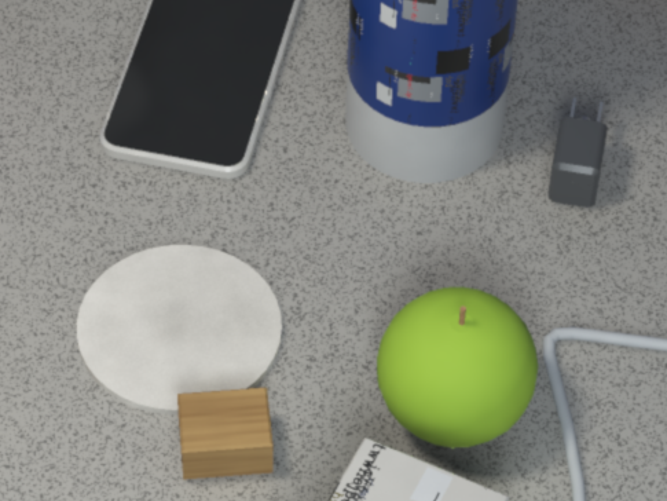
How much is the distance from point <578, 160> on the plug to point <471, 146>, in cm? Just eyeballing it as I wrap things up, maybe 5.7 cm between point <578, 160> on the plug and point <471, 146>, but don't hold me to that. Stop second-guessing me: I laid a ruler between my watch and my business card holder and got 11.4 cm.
About 5.1 cm.
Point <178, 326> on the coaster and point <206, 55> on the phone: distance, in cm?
About 16 cm.
